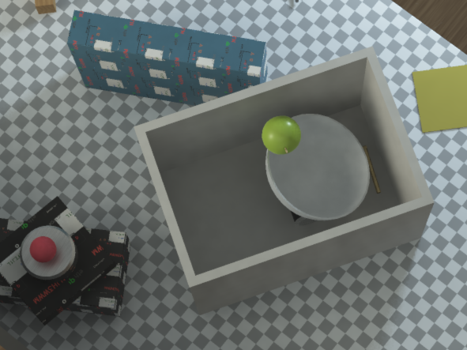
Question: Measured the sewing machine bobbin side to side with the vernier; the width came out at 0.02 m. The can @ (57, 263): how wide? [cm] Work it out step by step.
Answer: Depth: about 209.0 cm
Edges: (25, 270), (71, 239)
Apparent span = sqrt((71 - 25)^2 + (270 - 239)^2) = 55 px
Focal length: about 1370 px
Real span = depth * apparent span / focal length = 209.0 * 55 / 1370 = 8.4 cm
